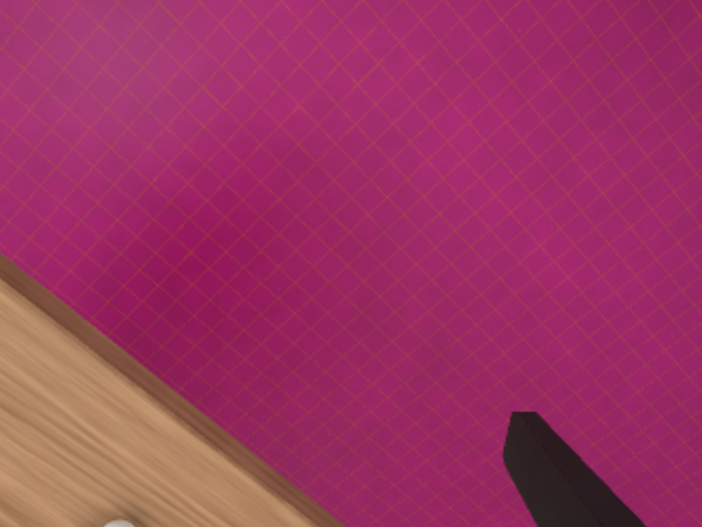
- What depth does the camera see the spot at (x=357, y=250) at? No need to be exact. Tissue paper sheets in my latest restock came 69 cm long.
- 125 cm
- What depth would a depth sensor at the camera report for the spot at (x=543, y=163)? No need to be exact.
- 125 cm
